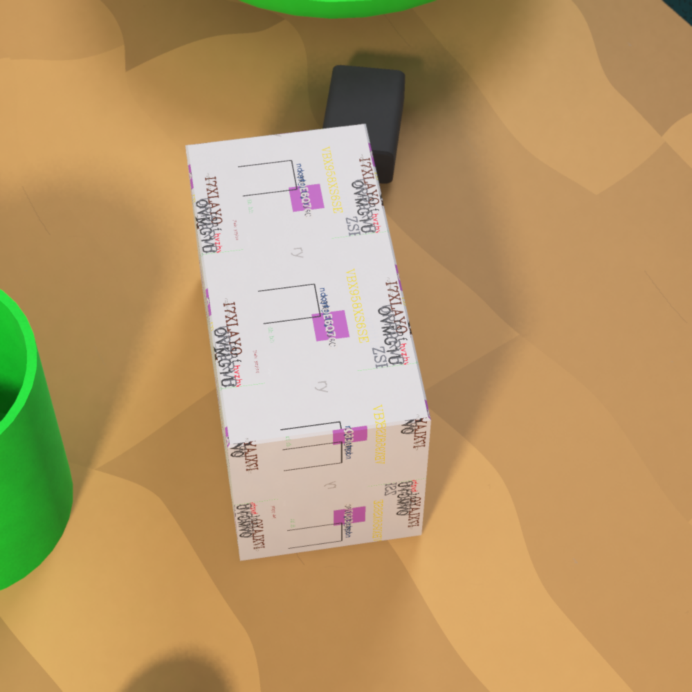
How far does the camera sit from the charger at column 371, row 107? 66.4 cm
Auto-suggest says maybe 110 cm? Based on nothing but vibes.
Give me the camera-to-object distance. 66.4 cm
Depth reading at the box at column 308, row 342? 53.2 cm
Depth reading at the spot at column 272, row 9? 68 cm
